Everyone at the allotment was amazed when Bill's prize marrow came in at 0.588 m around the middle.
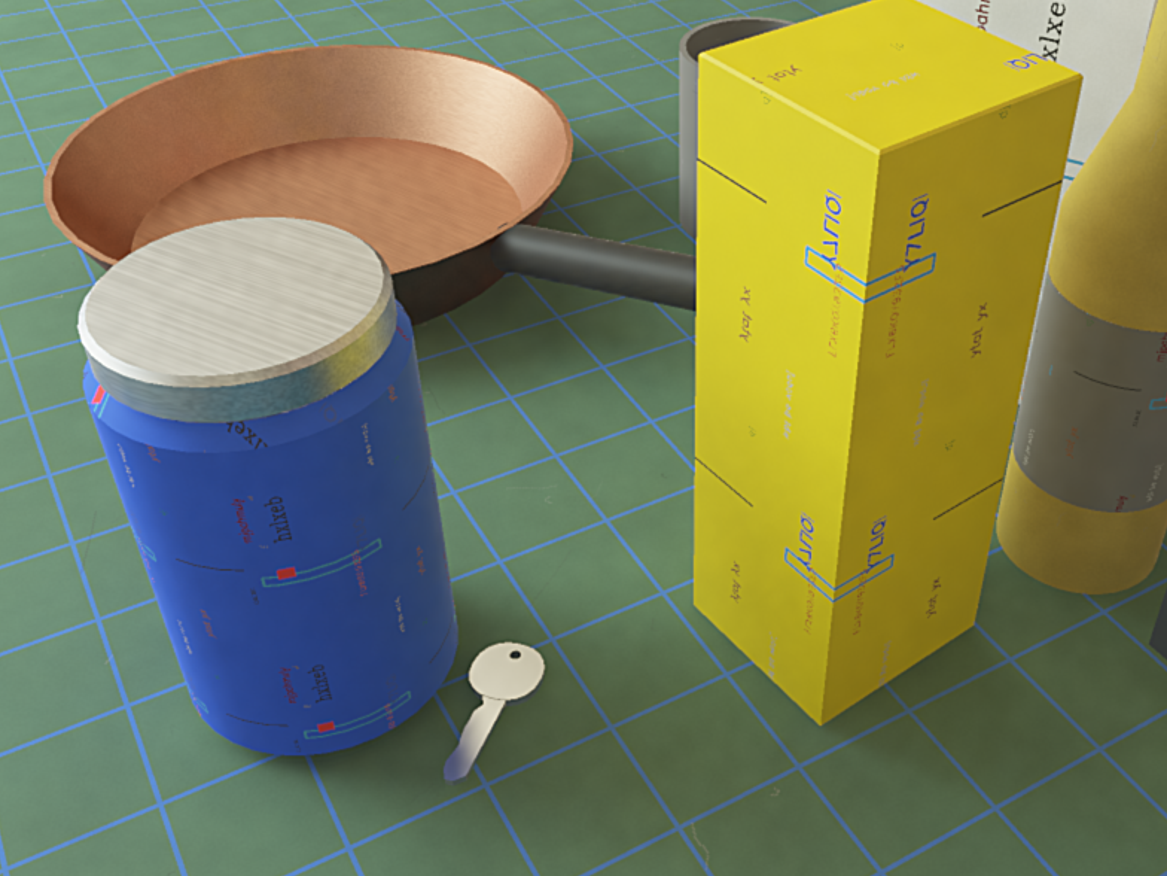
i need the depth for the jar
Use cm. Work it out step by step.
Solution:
Real span: about 8.3 cm
Endpoints: (134, 535), (427, 432)
Span in pixels = sqrt((427 - 134)^2 + (535 - 432)^2) = 311 px
Focal length: about 1350 px
Depth = focal length * real span / span in pixels = 1350 * 8.3 / 311 = 36.0 cm
